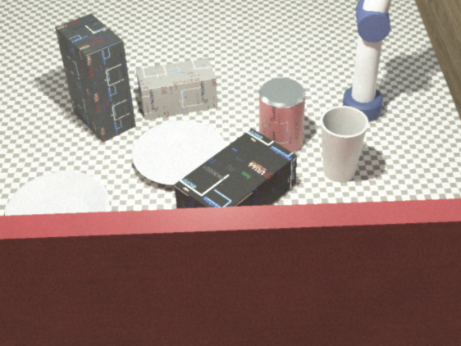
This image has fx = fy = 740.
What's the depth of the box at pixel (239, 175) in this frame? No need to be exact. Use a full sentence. Along the camera's viewing axis, the box at pixel (239, 175) is 108 centimeters out.
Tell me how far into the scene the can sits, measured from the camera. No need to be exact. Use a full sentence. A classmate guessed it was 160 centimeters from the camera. The camera is separated from the can by 114 centimeters.
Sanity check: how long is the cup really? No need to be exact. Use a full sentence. The overall length of the cup works out to 12 centimeters.
